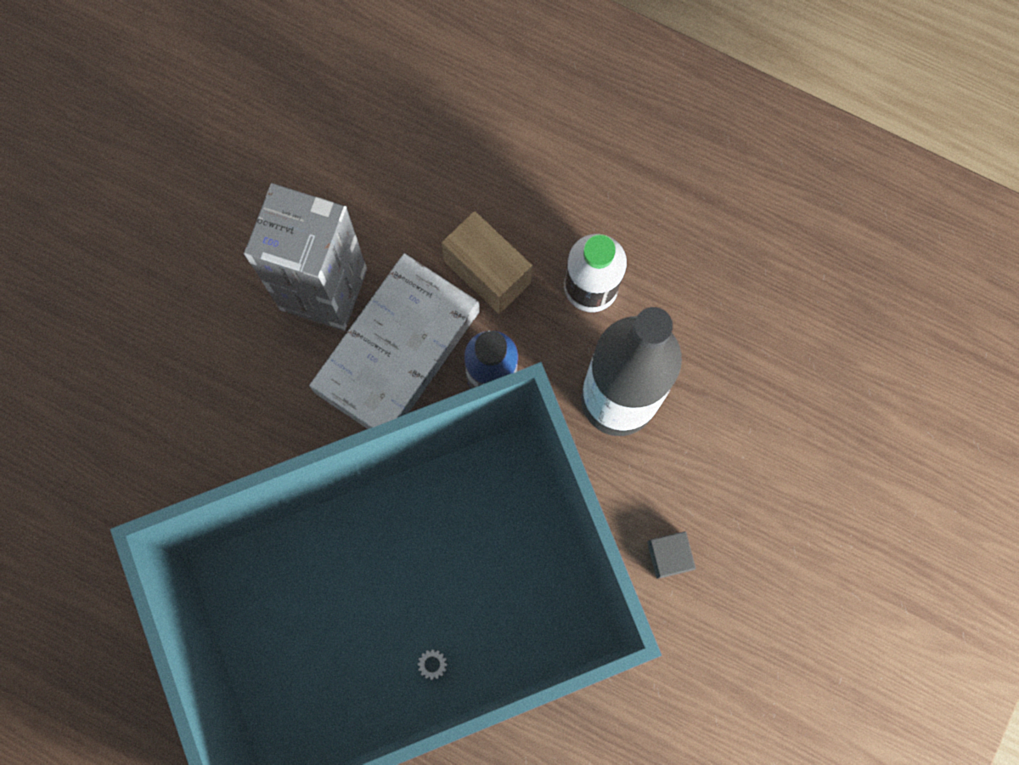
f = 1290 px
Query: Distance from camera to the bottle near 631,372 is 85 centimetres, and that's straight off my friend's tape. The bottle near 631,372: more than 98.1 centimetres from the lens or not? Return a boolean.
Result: False
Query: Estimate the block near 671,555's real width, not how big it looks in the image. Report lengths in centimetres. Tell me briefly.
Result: 3 centimetres
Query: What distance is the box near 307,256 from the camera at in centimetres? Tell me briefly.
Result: 88.7 centimetres.
